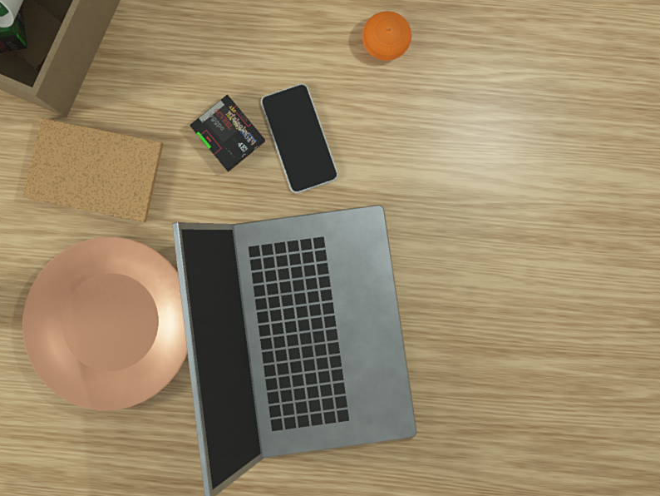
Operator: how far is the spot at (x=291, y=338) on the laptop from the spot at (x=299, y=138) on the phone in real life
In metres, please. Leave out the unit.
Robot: 0.29
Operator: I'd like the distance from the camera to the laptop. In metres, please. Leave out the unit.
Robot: 1.29
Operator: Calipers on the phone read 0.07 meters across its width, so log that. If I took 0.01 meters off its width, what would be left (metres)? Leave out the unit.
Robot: 0.06
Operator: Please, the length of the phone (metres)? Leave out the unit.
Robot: 0.15
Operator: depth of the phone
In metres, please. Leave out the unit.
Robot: 1.28
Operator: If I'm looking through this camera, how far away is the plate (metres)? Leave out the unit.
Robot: 1.26
